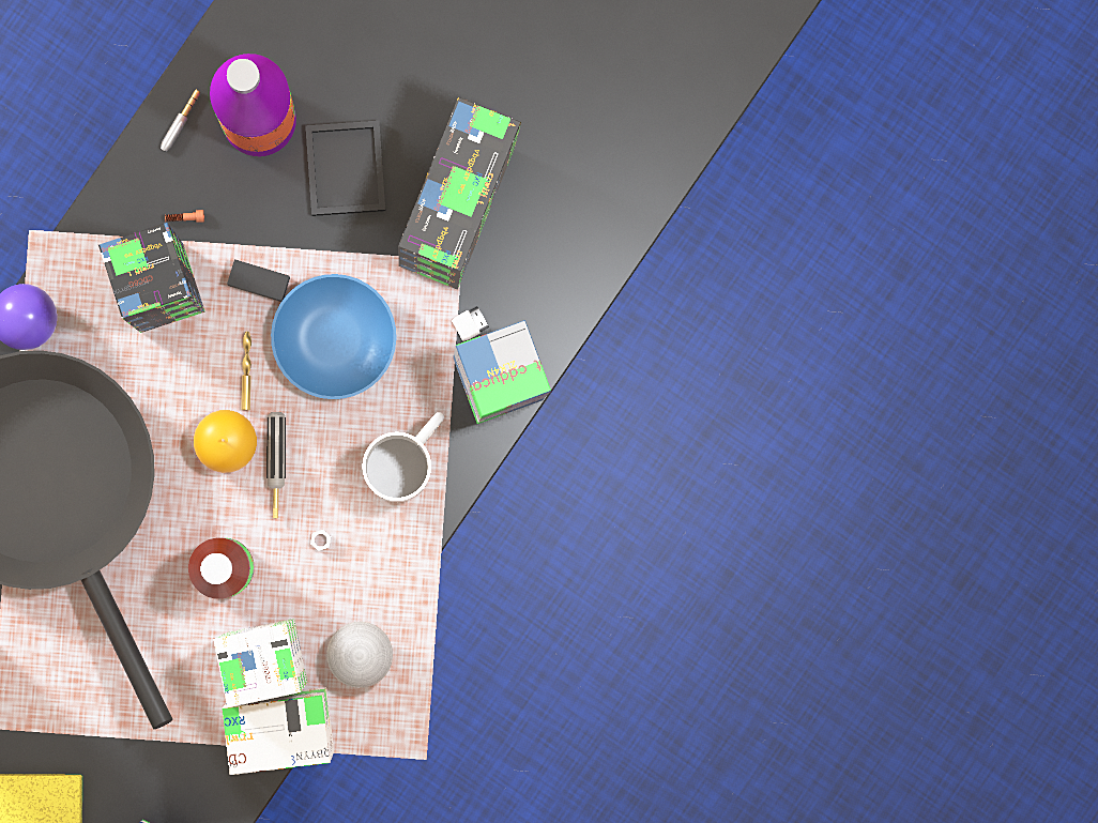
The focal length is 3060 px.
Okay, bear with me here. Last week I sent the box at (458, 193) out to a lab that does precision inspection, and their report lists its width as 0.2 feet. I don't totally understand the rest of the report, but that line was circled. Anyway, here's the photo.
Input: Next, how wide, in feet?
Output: 0.2 feet
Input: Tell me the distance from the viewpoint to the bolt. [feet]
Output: about 9.2 feet
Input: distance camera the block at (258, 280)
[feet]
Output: about 9.2 feet
